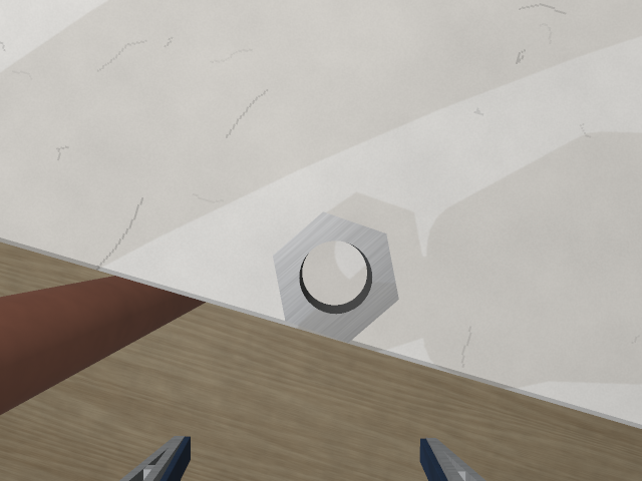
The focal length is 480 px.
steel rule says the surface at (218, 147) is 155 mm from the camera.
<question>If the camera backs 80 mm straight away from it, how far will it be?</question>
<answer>235 mm</answer>
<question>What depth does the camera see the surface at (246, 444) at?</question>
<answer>roughly 934 mm</answer>
